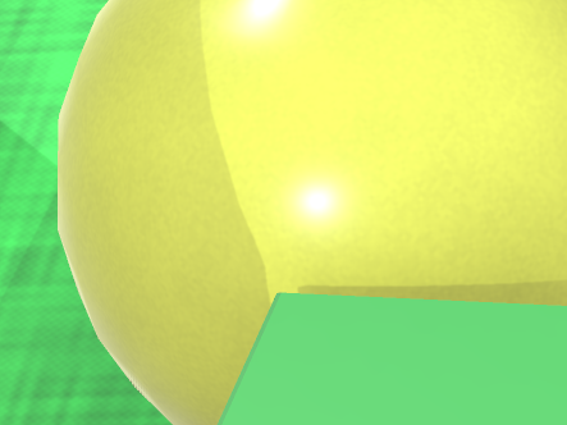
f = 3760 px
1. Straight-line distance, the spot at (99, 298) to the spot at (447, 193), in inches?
Roughly 1.9 inches.
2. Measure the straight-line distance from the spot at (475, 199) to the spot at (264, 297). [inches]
Roughly 1 inch.
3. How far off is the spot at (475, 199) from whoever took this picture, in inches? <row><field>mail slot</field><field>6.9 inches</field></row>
Roughly 16.3 inches.
